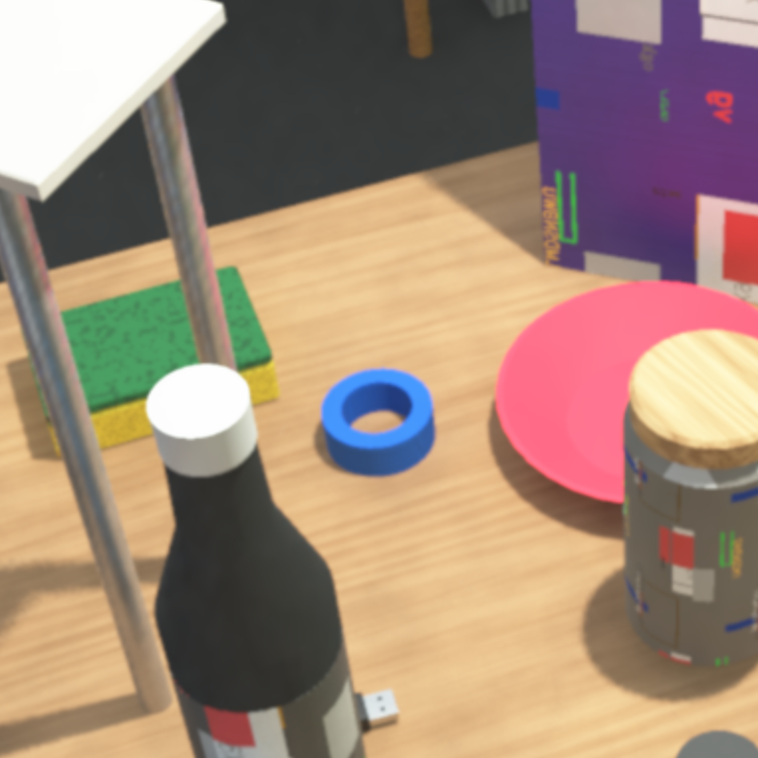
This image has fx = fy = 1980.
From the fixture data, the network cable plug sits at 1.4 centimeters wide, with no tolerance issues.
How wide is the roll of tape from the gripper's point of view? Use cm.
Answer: 4.9 centimeters
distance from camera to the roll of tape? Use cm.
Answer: 86.6 centimeters
